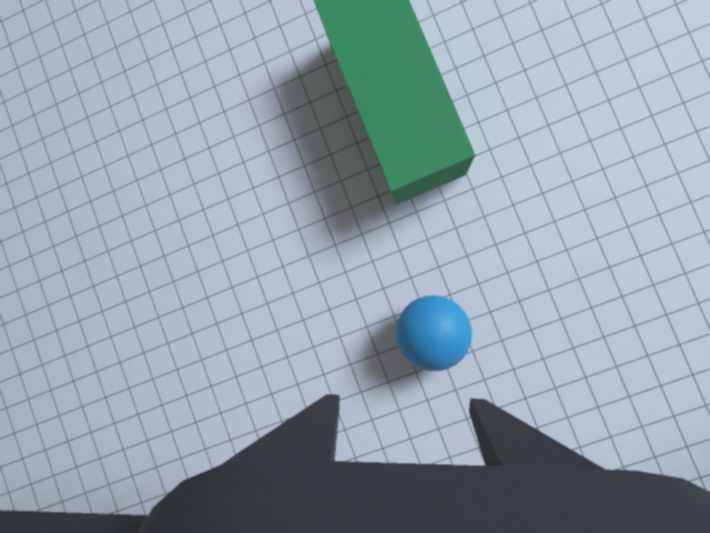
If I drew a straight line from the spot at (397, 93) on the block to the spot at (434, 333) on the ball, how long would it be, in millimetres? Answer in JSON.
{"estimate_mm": 116}

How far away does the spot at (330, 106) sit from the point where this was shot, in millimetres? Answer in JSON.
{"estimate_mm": 276}

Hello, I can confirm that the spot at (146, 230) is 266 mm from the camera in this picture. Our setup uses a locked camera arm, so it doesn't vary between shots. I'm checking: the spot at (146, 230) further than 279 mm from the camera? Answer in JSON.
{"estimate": false}

